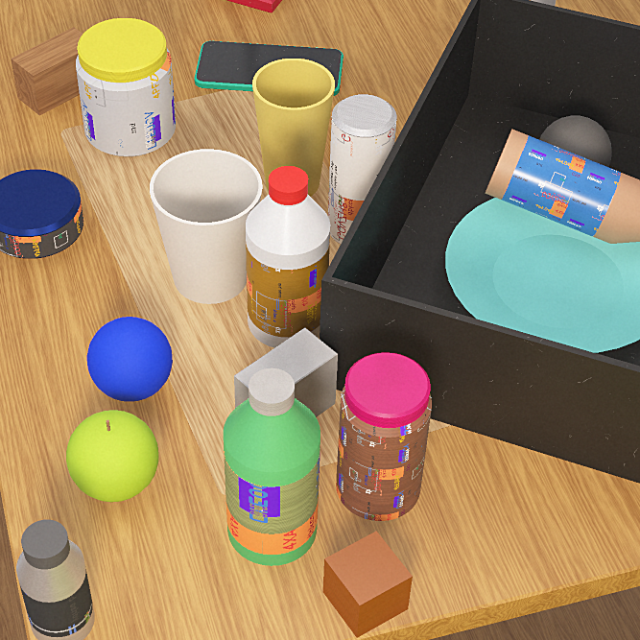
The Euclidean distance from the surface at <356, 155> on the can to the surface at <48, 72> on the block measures 34.8 centimeters.
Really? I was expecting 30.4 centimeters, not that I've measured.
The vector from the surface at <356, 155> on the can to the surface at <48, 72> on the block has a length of 34.8 centimeters.
